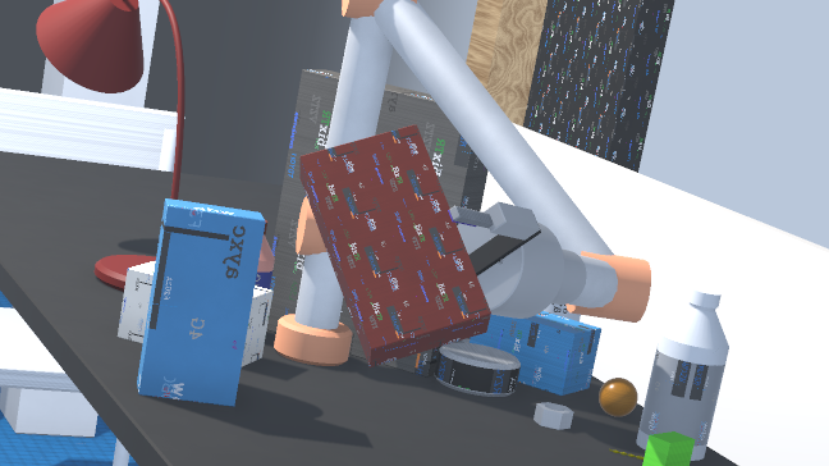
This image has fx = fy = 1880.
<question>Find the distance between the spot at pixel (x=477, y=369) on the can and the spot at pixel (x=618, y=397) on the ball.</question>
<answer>My estimate is 0.15 m.</answer>
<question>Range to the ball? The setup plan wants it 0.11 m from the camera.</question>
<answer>The depth is 1.89 m.</answer>
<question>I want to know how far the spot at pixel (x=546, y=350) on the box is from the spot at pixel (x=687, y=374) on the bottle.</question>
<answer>Around 0.22 m.</answer>
